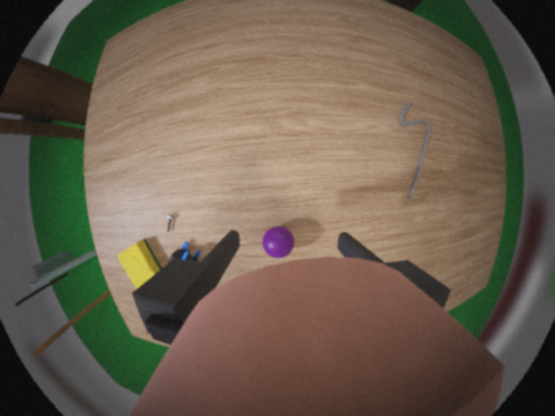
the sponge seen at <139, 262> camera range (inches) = 8.9
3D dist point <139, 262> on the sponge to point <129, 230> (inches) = 2.4
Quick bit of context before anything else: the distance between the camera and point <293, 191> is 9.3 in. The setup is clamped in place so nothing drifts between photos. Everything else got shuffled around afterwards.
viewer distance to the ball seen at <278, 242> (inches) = 8.1
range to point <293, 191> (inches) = 9.3
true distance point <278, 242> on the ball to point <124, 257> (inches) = 10.2
